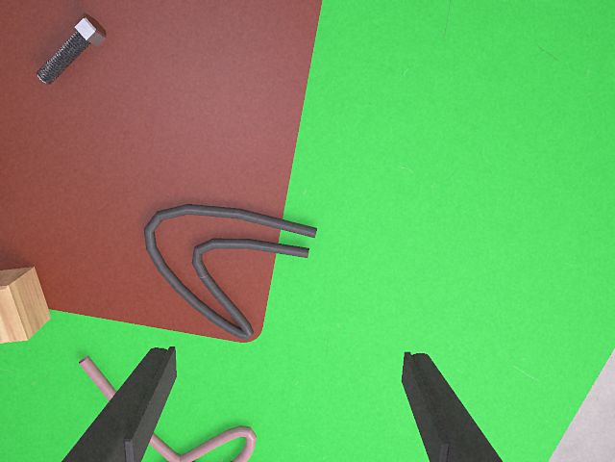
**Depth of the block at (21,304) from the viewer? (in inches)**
10.2 inches

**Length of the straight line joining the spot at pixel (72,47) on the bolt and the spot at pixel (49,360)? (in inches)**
7.2 inches

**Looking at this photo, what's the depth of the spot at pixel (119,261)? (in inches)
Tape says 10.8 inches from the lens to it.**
10.8 inches

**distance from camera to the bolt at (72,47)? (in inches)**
9 inches

